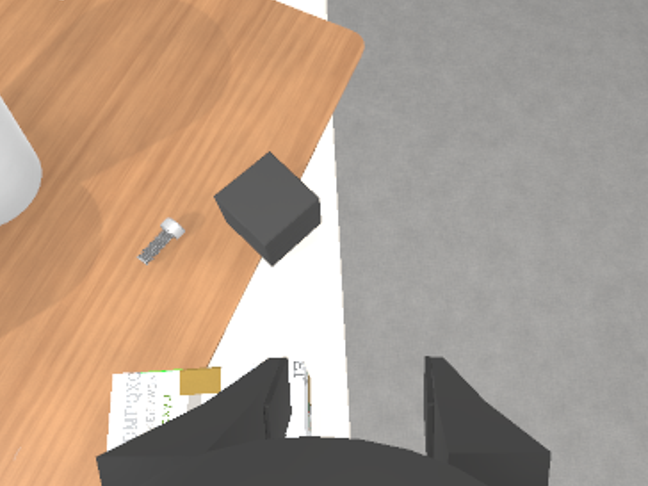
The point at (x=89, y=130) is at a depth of 37.1 cm.
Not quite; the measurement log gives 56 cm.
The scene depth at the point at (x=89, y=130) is 56 cm.
